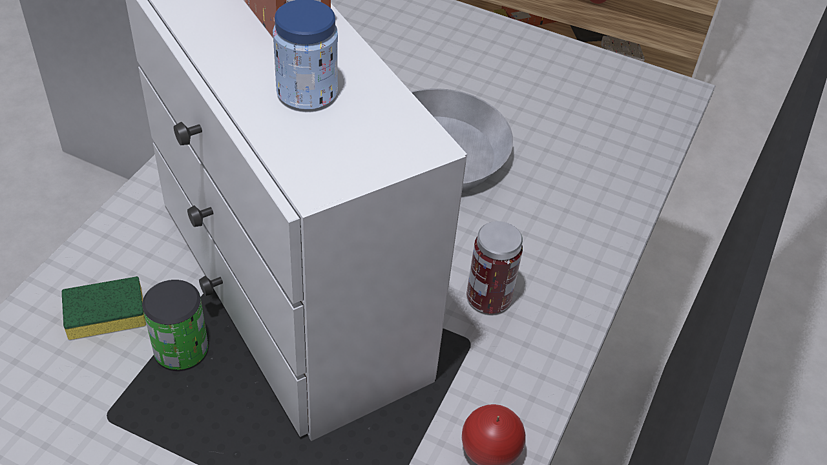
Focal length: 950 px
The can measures 72 mm across.
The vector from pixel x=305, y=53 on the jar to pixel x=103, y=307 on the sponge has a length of 553 mm.
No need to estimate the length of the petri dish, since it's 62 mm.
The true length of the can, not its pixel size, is 125 mm.
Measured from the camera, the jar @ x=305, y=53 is 961 mm away.
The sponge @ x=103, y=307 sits 1310 mm from the camera.
